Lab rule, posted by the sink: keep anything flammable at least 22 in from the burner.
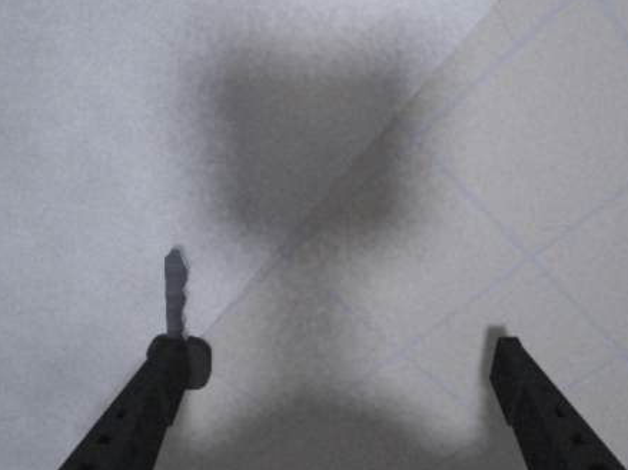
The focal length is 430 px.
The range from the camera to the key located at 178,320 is 4.9 in.
